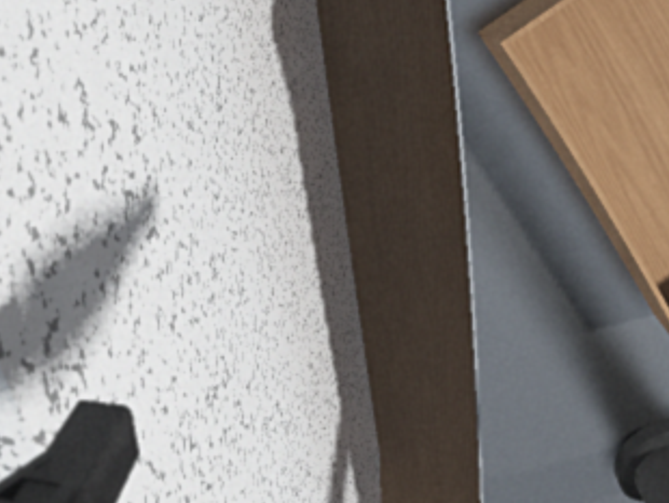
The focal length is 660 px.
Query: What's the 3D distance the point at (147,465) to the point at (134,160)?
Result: 4 inches
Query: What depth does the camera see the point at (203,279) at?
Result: 11.4 inches
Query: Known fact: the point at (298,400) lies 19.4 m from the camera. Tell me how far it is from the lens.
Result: About 19.4 inches, going by the photo. Is 19.4 m a typo?
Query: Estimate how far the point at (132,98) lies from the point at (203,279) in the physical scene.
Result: 3.8 inches
